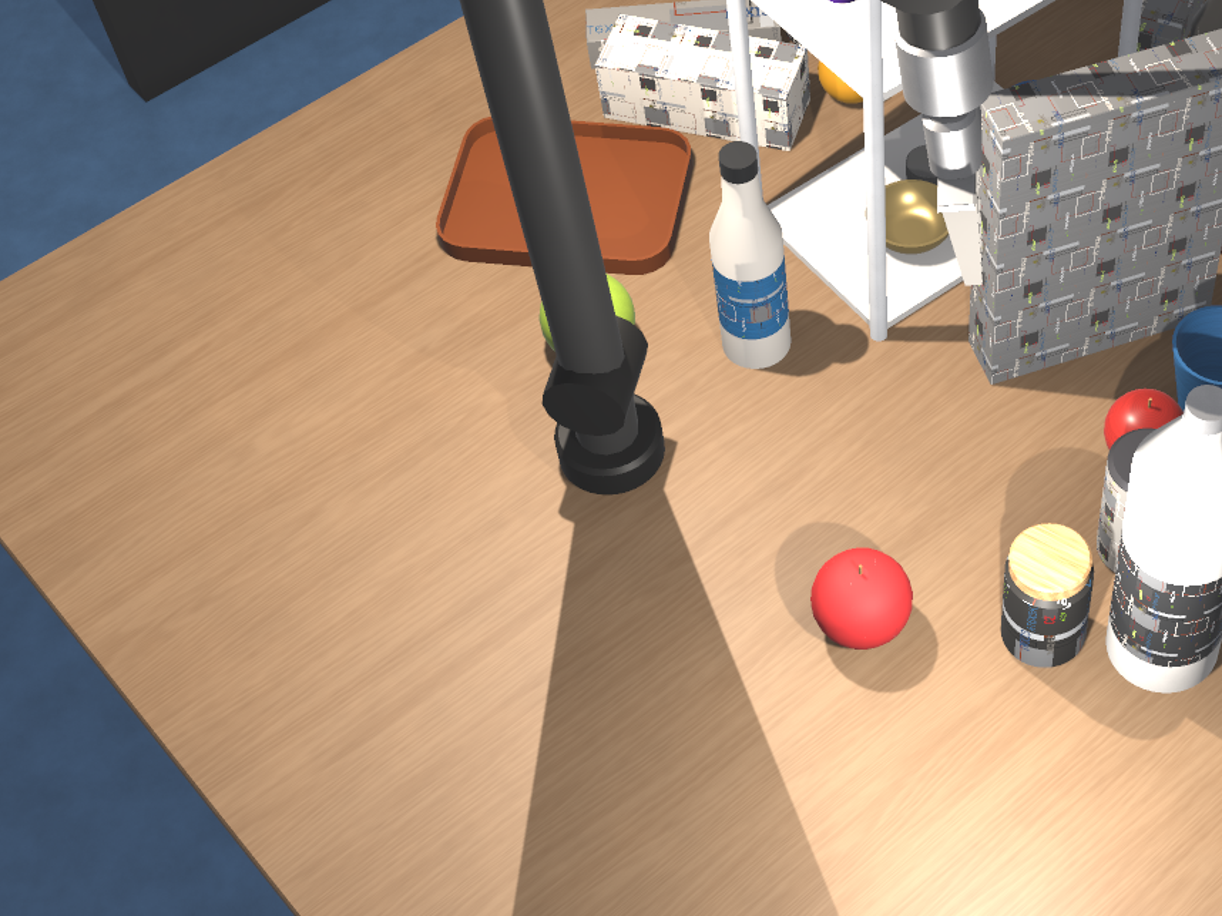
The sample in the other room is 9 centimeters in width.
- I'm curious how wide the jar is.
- 6 centimeters.
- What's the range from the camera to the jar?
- 148 centimeters.
